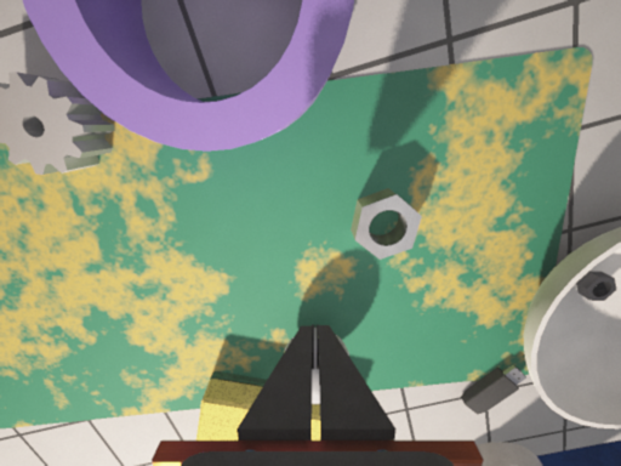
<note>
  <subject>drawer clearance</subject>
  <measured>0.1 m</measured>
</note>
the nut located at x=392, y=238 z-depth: 0.17 m
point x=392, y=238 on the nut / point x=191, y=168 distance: 0.12 m
